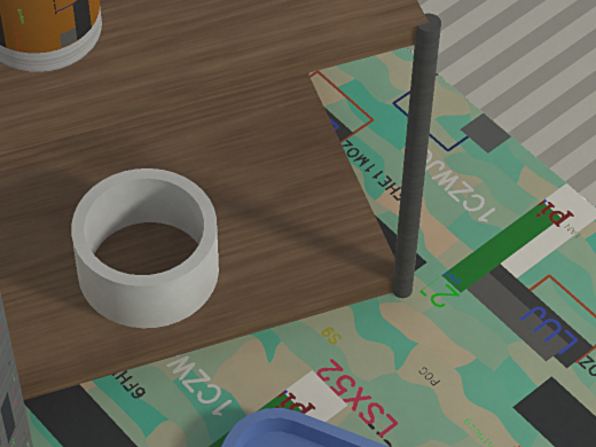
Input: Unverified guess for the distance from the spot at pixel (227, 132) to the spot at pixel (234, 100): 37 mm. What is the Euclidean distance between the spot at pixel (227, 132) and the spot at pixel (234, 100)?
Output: approx 29 mm
